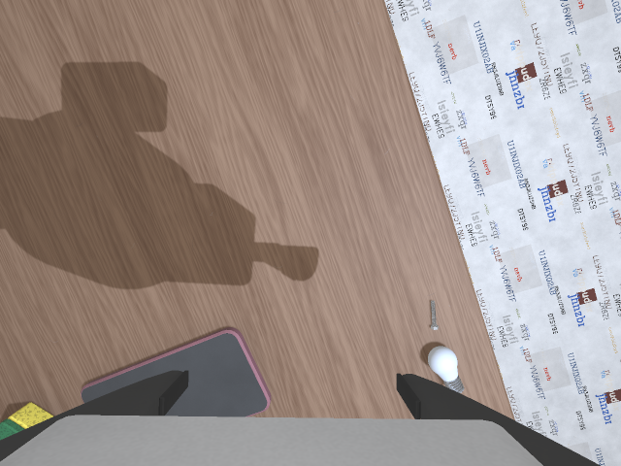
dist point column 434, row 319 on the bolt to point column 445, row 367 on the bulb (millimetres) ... 33
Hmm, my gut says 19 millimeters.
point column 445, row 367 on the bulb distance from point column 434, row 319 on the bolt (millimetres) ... 33
